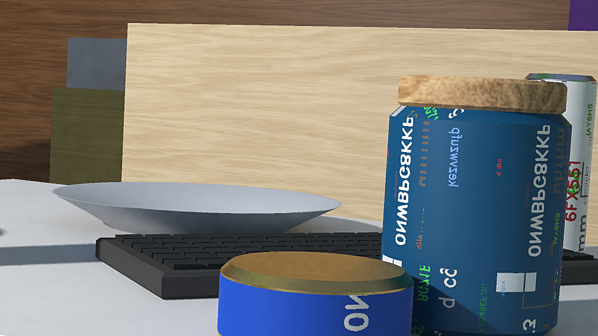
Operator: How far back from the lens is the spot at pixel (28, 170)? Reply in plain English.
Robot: About 3484 millimeters from the camera.
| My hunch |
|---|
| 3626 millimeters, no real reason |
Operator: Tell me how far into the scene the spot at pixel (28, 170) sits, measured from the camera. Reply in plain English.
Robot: Maybe 3484 millimeters.
